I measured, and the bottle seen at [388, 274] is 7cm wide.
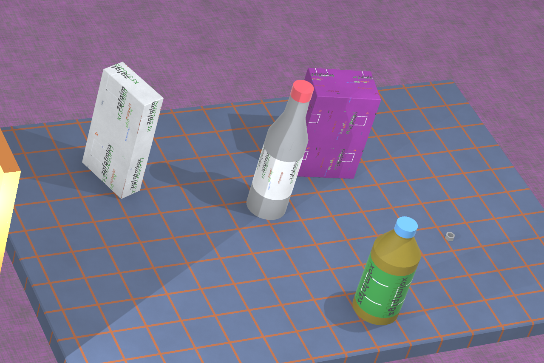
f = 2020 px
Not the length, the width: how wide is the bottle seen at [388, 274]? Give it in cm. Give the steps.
True span ≈ 7.0 cm (your figure)
So the width is 7.0 cm.
